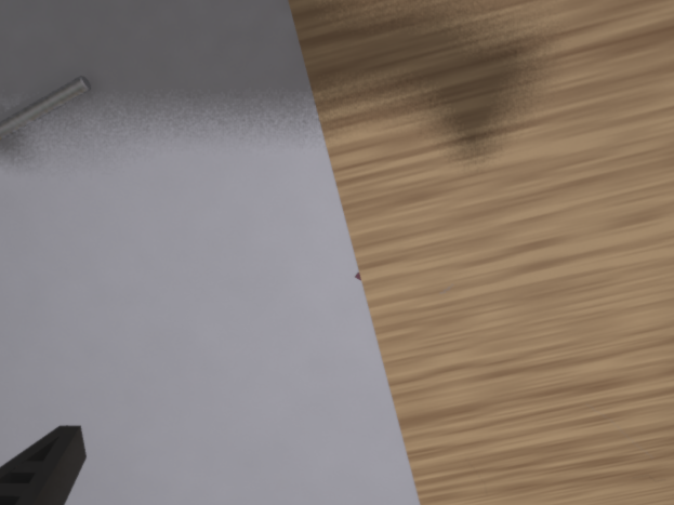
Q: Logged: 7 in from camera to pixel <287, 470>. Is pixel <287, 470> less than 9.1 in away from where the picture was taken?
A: Yes.
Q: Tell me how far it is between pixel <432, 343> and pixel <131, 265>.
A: Approximately 3 in.
